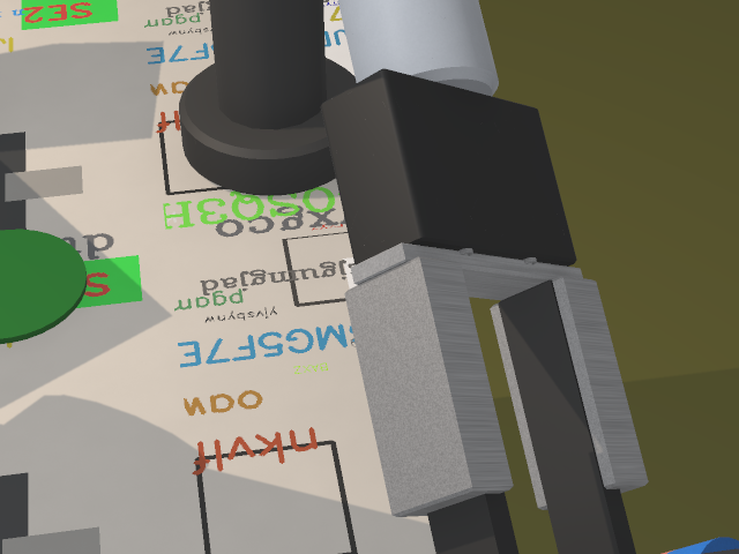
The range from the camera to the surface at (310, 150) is 98.1 centimeters.
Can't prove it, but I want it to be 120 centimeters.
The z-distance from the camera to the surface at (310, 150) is 98.1 centimeters.
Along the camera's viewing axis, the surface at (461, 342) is 49.1 centimeters out.
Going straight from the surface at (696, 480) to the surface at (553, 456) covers 115 centimeters.
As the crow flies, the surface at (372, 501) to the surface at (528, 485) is 85 centimeters.
